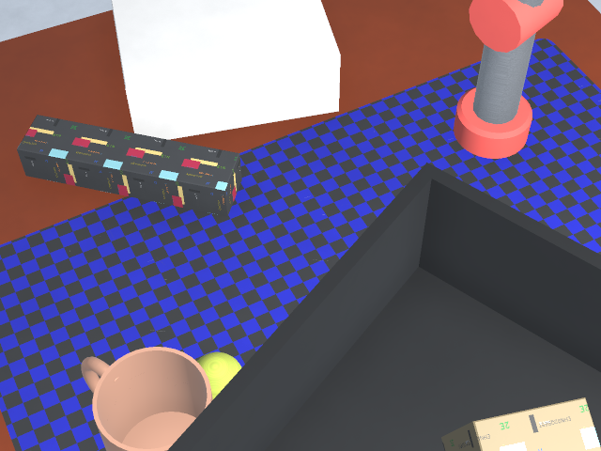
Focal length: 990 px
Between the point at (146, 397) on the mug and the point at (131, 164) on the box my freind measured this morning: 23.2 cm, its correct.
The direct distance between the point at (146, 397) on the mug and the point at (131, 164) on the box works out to 23.2 cm.
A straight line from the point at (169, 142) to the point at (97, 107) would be 12.4 cm long.
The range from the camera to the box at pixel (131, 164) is 88.4 cm.
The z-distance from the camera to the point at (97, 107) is 98.3 cm.
